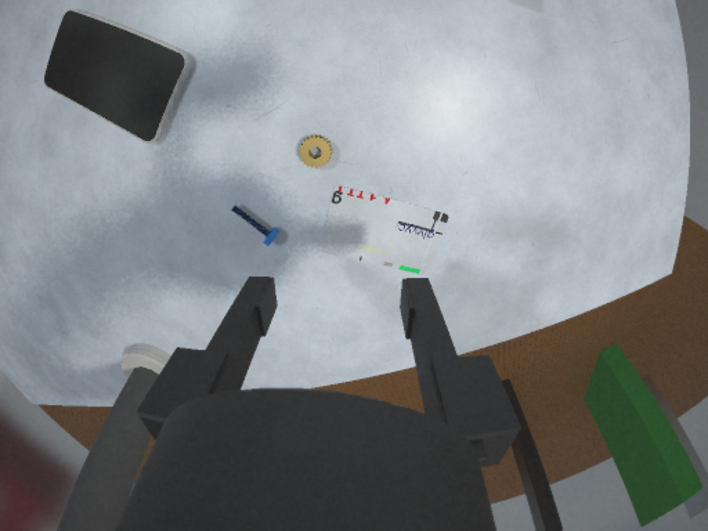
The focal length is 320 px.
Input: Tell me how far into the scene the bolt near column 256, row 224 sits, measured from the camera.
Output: 8.7in
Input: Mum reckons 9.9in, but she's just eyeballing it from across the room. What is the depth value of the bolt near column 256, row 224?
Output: 8.7in
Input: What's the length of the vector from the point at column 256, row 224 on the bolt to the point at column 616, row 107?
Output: 11.8in
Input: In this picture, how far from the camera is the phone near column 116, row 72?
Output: 6.2in
